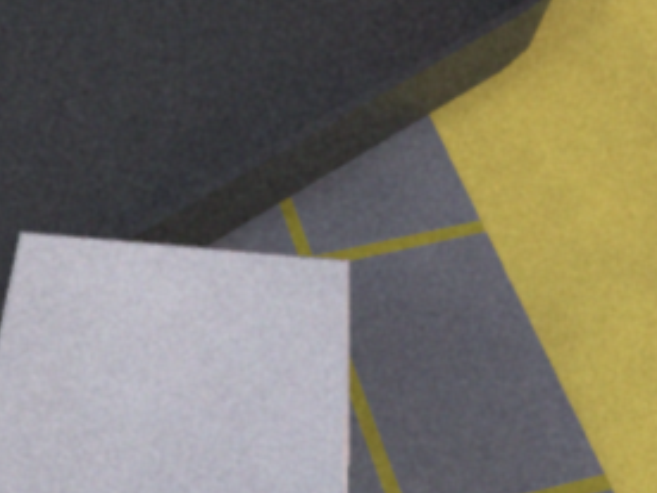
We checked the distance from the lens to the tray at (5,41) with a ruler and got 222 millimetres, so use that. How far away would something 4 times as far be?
888 millimetres
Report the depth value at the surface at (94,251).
139 millimetres
